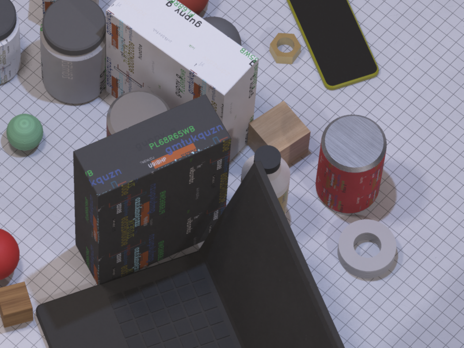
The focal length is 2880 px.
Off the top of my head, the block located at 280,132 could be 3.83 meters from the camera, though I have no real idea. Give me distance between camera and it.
About 3.31 meters
